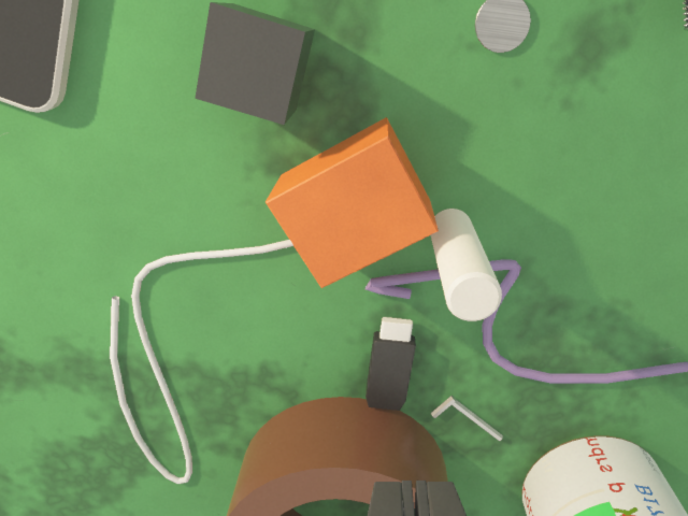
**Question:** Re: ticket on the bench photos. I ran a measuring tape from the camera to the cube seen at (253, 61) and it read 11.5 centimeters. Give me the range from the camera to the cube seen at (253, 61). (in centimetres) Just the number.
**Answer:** 11.5

